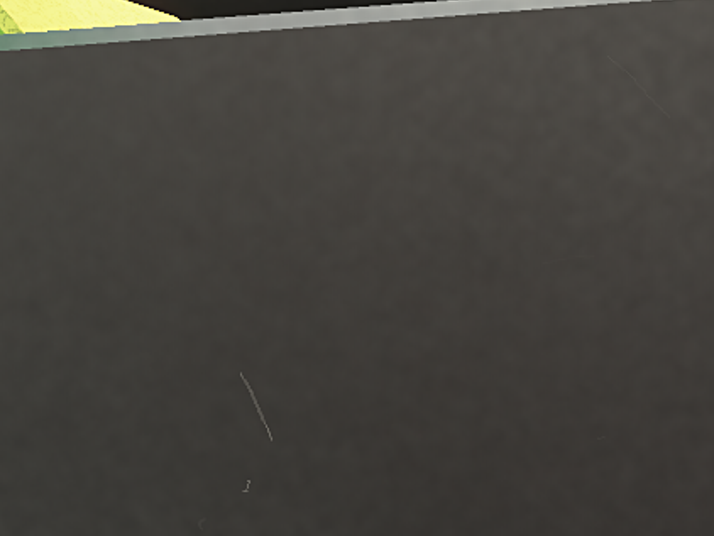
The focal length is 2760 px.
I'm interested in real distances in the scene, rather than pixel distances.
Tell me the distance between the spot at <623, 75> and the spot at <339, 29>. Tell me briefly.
Roughly 4.2 centimetres.

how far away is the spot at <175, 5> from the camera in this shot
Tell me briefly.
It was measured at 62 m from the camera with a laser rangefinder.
62 m can't be right. It looks like about 62 centimetres.

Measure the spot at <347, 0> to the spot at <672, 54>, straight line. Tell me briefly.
roughly 25.1 centimetres

